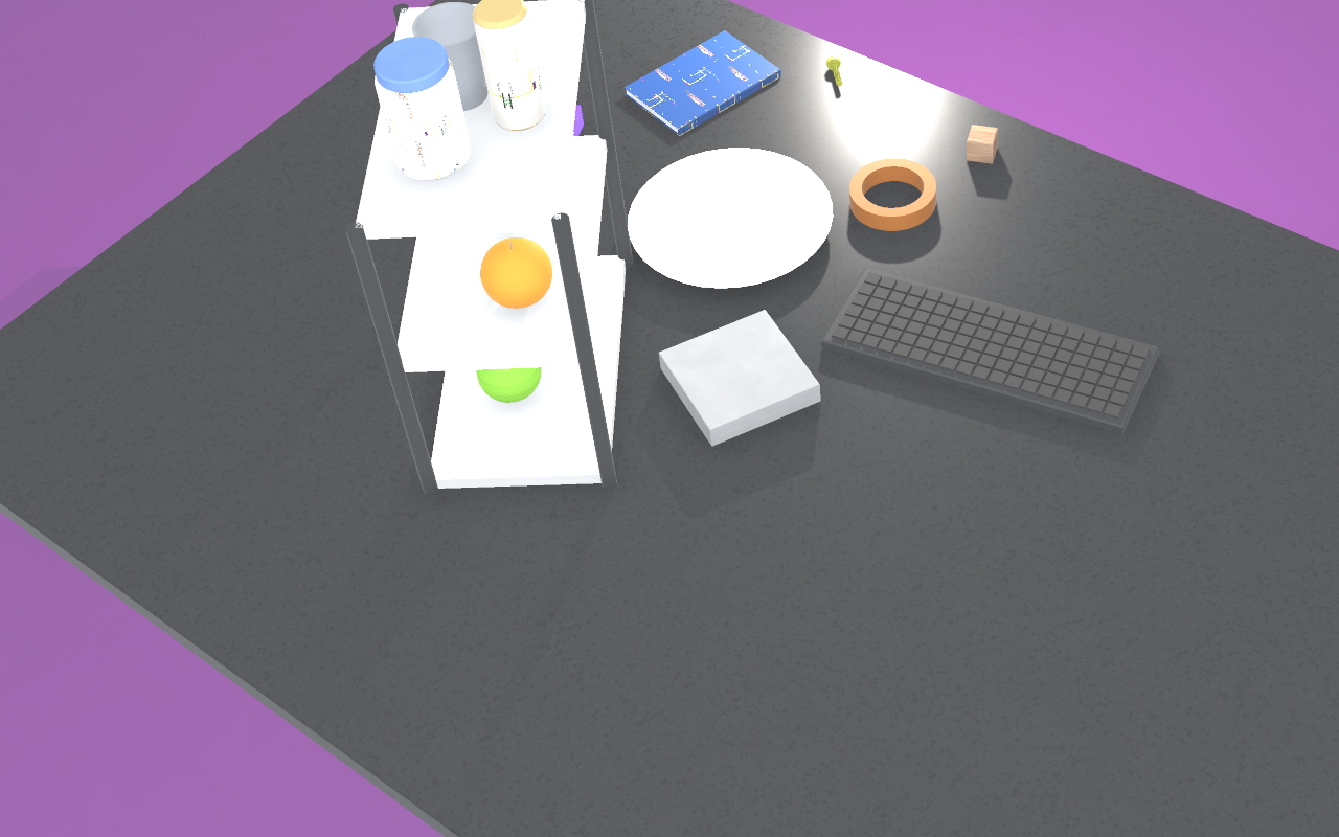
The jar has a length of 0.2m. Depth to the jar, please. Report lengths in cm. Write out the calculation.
Actual size = 20.0 cm (given)
Edge pixels: (404, 39), (440, 178)
Size in pixels = √((440 - 404)² + (178 - 39)²) = 144 px
Focal length ≈ 1970 px
Distance = focal length × actual size / size in pixels = 1970 × 20.0 / 144 = 273.6 cm
